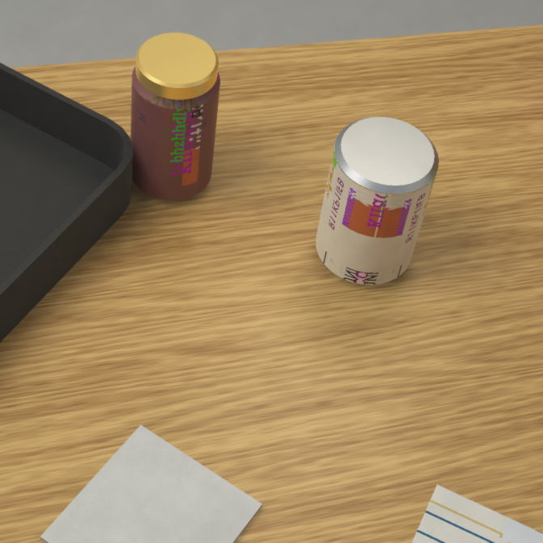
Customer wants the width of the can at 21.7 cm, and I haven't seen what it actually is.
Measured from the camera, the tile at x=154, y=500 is 75.2 cm away.
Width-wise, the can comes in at 7.2 cm.
